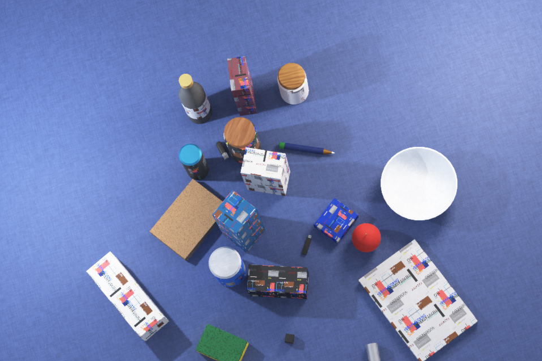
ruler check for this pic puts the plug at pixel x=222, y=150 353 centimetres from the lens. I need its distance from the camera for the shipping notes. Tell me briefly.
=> The depth of the plug at pixel x=222, y=150 is 353 centimetres.
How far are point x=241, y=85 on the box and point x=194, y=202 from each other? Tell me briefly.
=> As the crow flies, point x=241, y=85 on the box to point x=194, y=202 is 37 centimetres.
